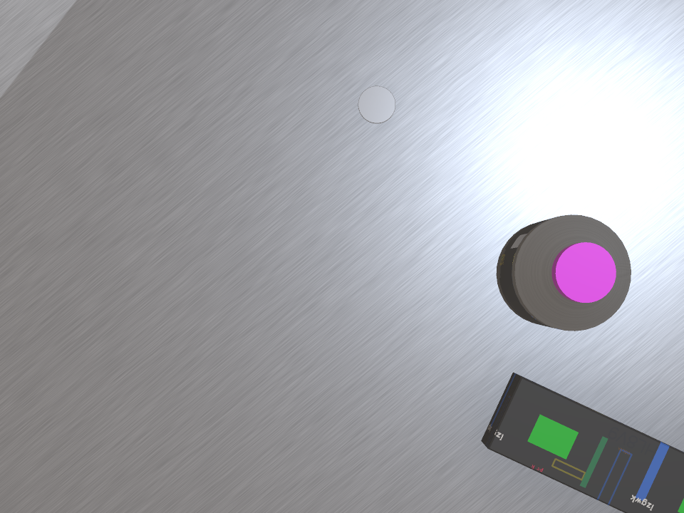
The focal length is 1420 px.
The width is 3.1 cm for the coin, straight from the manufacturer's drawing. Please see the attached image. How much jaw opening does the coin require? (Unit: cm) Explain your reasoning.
True span ~ 3.1 cm, as given
Answer: 3.1 cm
